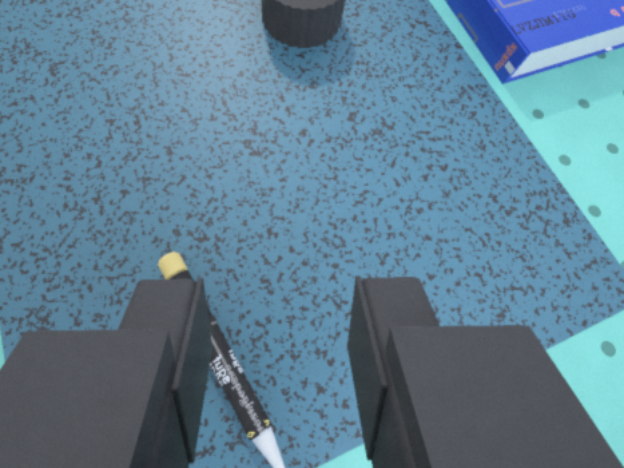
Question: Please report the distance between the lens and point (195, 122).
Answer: I'd say 19.8 centimetres.

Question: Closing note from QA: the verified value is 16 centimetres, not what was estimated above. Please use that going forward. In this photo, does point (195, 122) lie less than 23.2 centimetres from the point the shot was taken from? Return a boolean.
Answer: true

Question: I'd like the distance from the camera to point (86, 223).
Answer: 14.4 centimetres from the camera.

